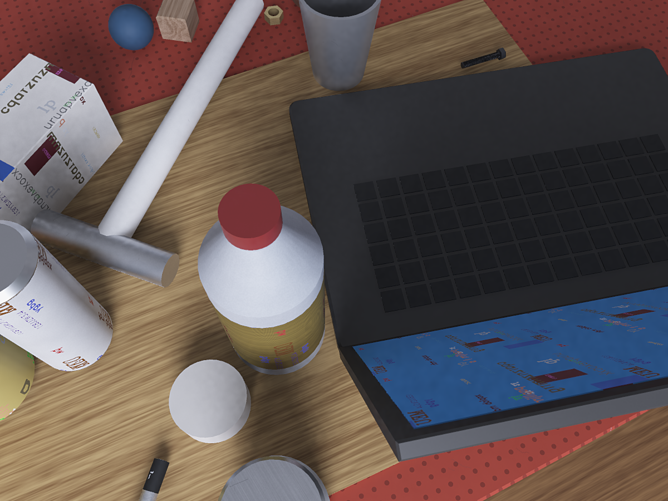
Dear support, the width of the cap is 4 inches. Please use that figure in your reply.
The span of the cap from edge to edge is 4 inches.
